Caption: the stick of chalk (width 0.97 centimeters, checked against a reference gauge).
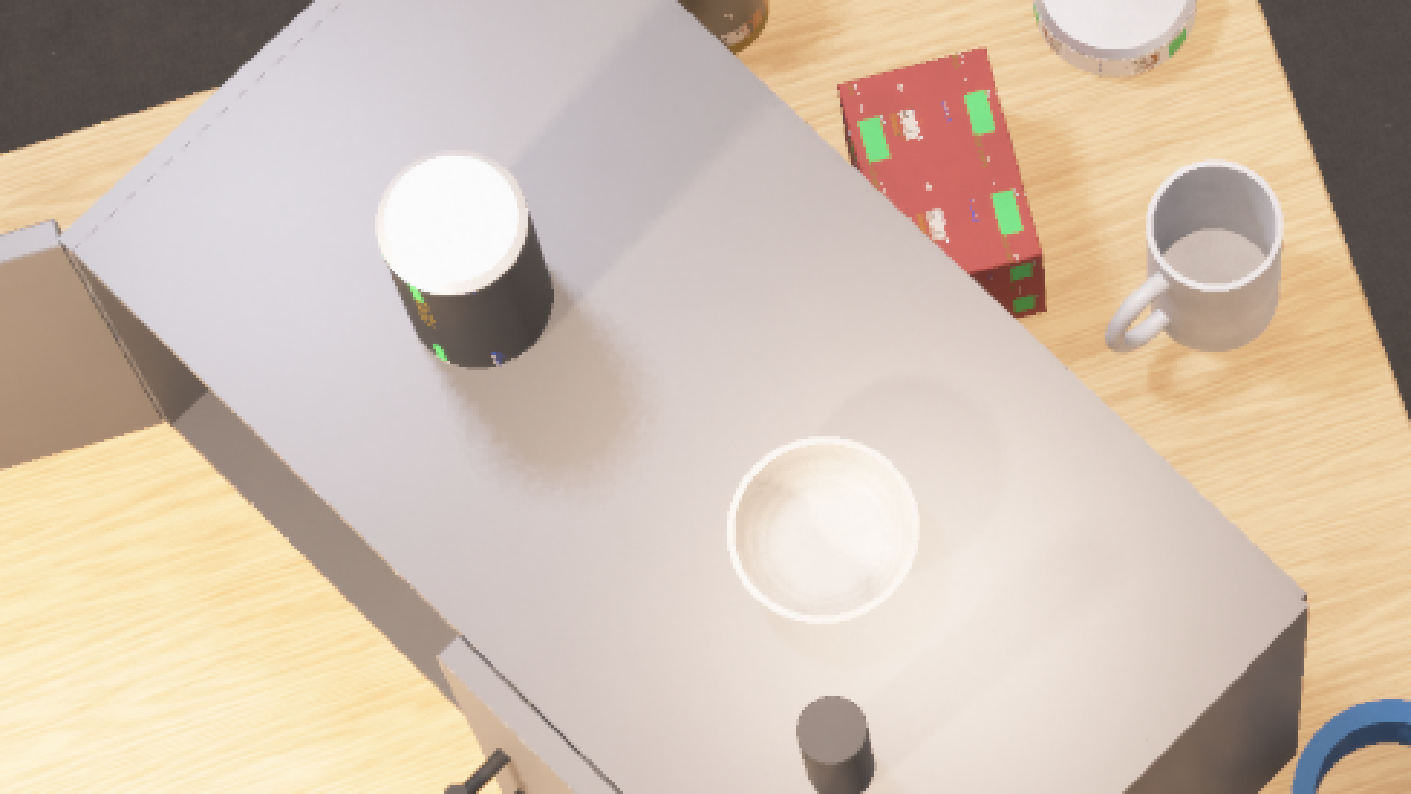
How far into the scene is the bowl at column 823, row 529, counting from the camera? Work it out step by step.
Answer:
Real size ~ 8.5 cm
Edges: (728, 529), (919, 529)
Apparent size = 919 - 728 = 191 px
Focal length ~ 6040 px
Distance = focal length * real size / apparent size = 6040 * 8.5 / 191 = 268.8 cm
